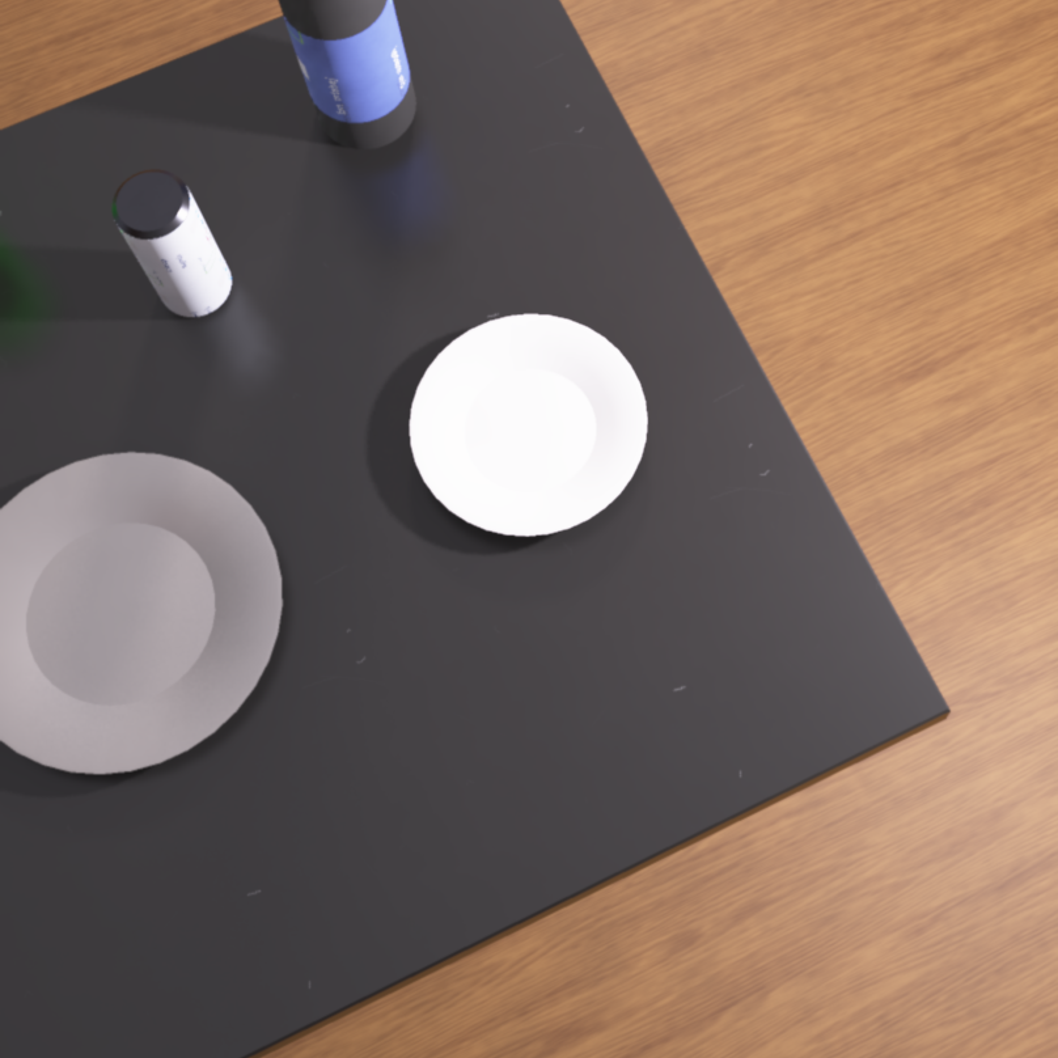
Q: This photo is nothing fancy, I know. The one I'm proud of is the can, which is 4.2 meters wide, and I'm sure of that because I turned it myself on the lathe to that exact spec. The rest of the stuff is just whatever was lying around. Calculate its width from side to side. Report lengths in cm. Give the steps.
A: 4.2 meters can't be right, so I'll go by the picture.
Depth ~ 128.6 cm
Endpoints: (139, 260), (206, 226)
Span in the image = sqrt((206 - 139)**2 + (260 - 226)**2) = 75 px
Focal length ~ 1870 px
Actual span = depth * span in the image / focal length = 128.6 * 75 / 1870 = 5.2 cm
